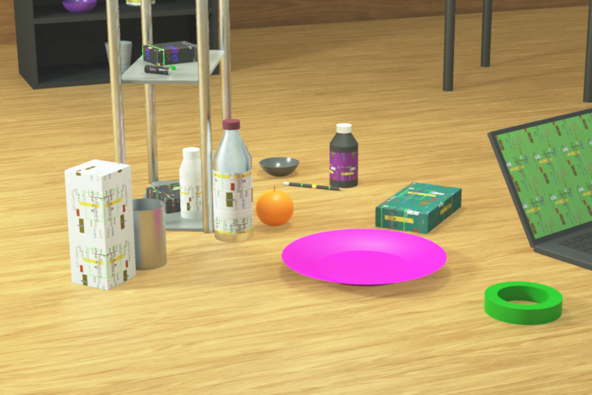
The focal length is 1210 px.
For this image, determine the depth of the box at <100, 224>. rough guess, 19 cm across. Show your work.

Actual size ≈ 10.0 cm
Endpoints: (68, 226), (133, 223)
Apparent size = sqrt((133 - 68)^2 + (226 - 223)^2) = 65 px
Depth = focal length * actual size / apparent size = 1210 * 10.0 / 65 = 186.2 cm
